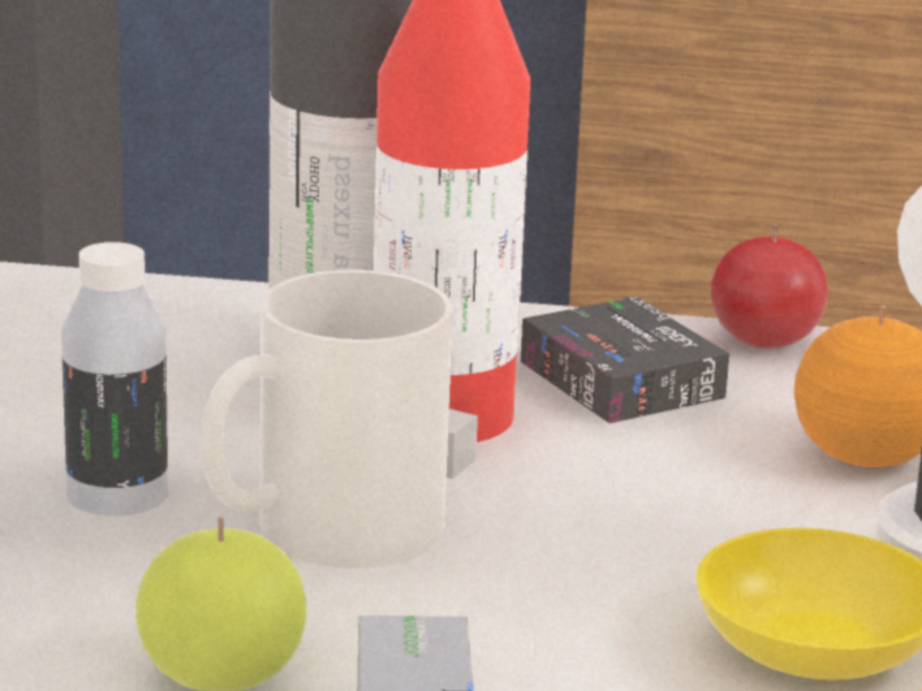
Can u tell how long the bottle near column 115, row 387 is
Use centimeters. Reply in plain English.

Approximately 13.1 centimetres.

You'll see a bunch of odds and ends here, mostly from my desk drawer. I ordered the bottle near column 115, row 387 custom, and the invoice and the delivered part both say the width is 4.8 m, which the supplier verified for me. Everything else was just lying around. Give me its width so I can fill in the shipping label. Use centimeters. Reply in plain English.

That 4.8 m doesn't fit this picture. I'd estimate 4.8 centimetres.

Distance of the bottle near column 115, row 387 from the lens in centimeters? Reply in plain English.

About 113.2 centimetres.

